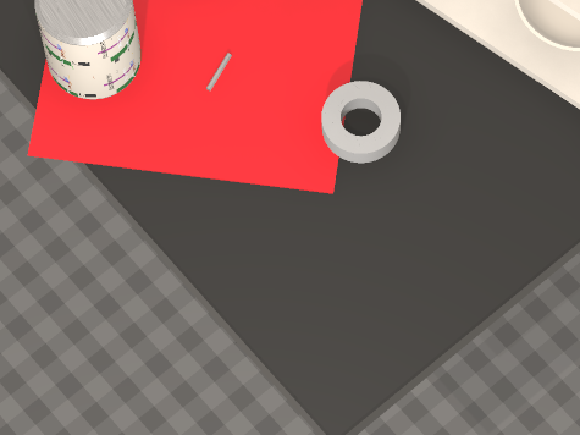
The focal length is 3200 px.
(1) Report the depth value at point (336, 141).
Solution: 2.48 meters from the camera.
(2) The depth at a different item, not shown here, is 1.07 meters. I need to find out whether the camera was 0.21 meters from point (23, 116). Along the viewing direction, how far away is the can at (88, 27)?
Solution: Approximately 2.42 meters.
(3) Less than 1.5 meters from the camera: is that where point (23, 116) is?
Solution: No.
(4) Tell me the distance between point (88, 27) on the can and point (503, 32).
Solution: The distance is about 0.34 meters.
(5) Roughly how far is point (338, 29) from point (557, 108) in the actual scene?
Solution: 0.18 meters or so.
